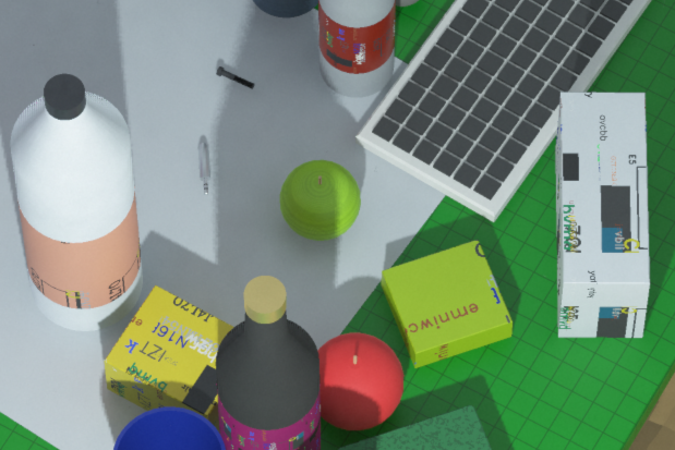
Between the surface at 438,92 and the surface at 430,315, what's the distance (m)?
0.2
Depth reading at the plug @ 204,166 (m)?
3.6
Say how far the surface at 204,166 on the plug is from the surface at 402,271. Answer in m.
0.19
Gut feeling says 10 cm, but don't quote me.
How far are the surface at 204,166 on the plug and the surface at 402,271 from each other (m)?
0.19
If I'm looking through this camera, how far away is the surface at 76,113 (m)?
3.29
